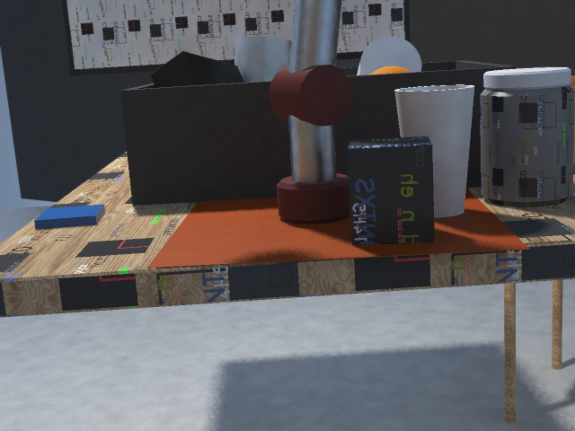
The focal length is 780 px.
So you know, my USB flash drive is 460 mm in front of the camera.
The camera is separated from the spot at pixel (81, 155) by 5251 mm.
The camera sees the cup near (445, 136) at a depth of 651 mm.
